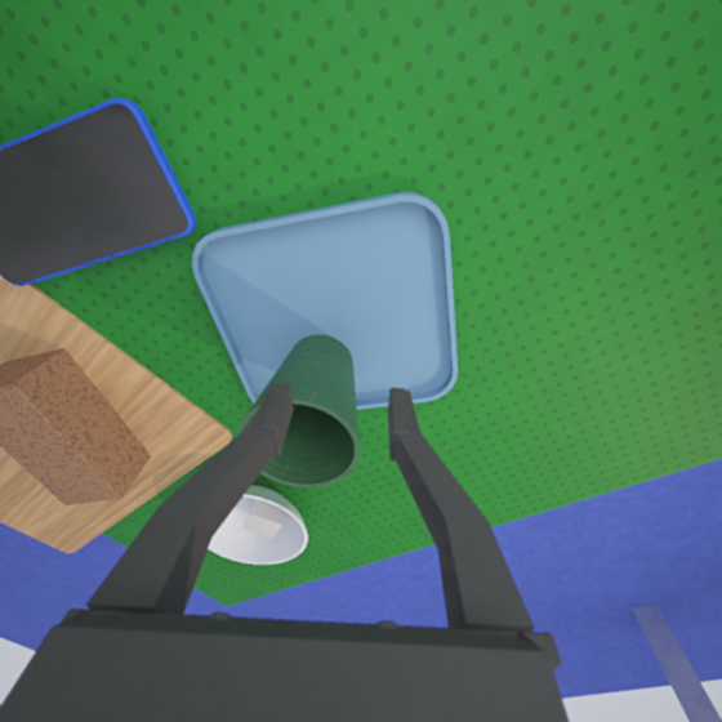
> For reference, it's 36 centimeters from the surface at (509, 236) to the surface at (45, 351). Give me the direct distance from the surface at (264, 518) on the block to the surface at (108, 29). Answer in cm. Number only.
37.2
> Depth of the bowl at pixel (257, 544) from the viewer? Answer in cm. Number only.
40.2
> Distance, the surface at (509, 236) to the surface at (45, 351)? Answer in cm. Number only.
36
